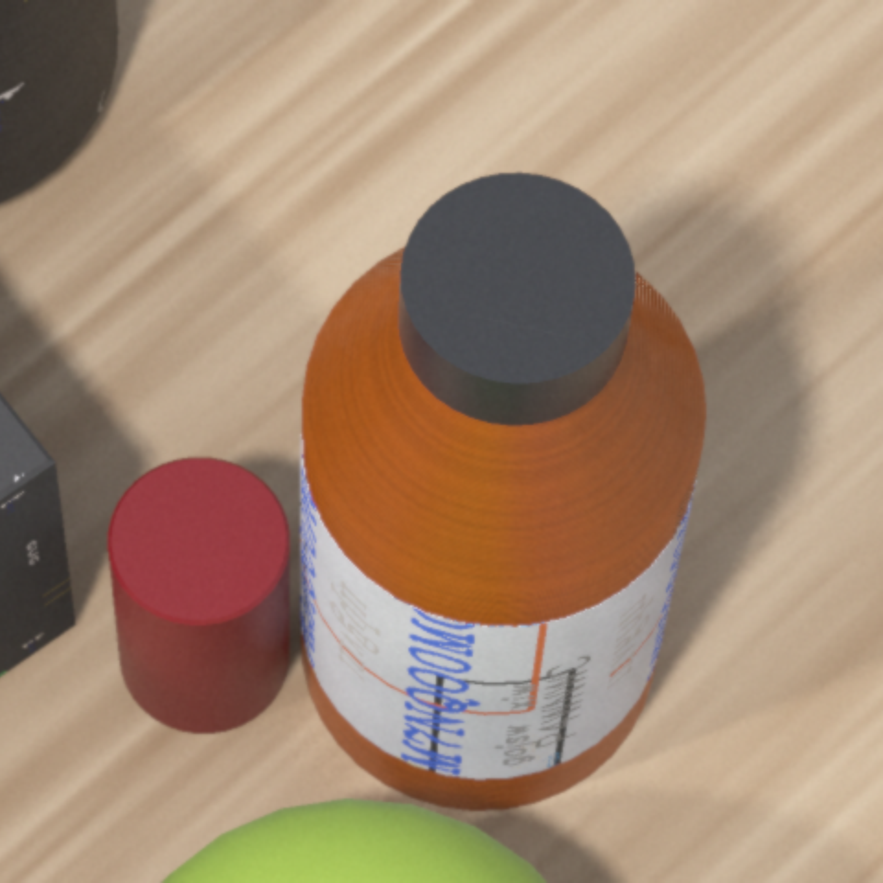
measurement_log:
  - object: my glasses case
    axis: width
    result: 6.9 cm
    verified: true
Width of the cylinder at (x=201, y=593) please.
2.6 cm

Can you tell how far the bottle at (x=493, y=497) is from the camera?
56.3 cm

